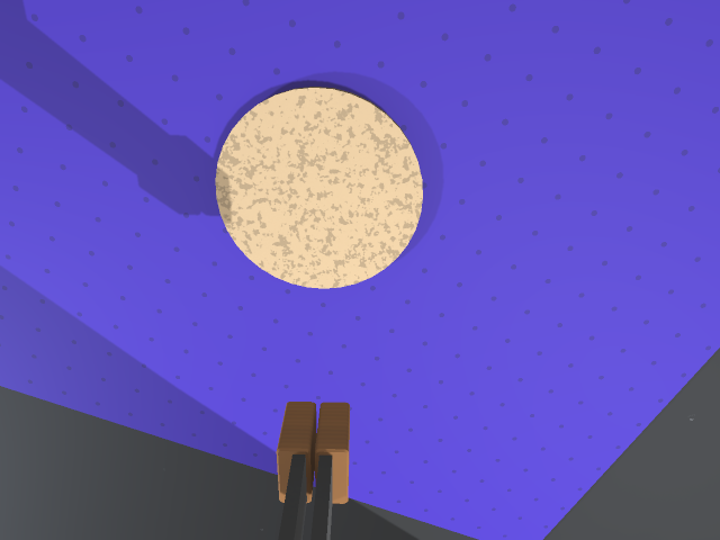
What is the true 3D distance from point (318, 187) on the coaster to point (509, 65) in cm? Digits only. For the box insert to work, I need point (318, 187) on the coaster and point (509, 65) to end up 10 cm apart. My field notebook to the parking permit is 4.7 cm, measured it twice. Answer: 8.5
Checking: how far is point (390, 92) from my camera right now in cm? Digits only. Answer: 18.9
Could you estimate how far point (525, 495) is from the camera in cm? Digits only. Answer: 28.3
